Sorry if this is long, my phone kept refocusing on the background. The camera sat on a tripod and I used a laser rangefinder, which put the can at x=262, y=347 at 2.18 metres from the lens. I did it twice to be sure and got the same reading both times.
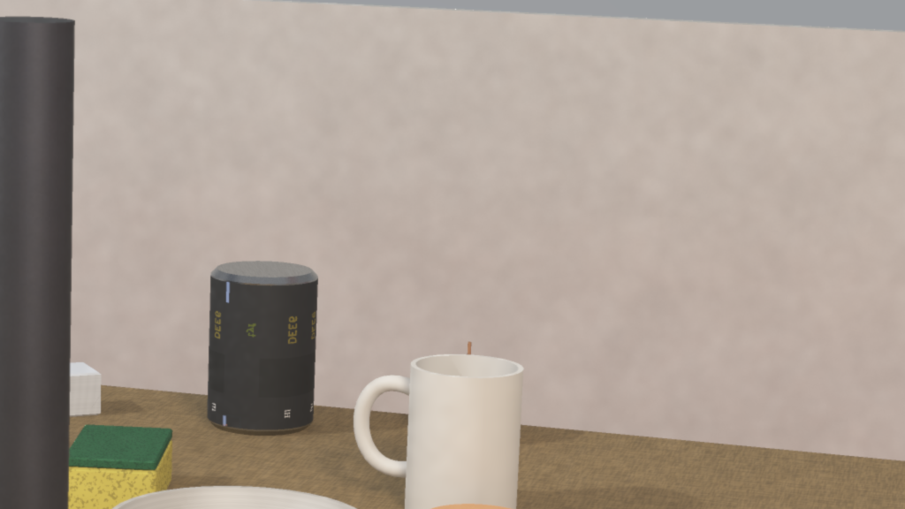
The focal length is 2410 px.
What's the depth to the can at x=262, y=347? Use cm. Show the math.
Distance from the camera = 218.0 cm (given)
Answer: 218.0 cm
